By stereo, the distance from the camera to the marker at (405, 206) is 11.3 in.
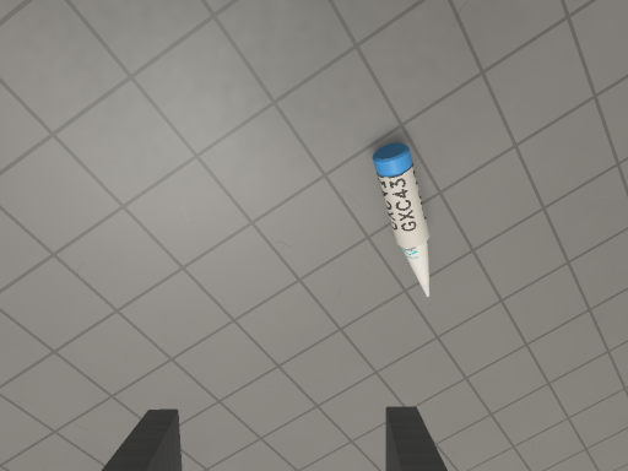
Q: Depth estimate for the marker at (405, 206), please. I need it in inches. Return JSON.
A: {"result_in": 11.3}
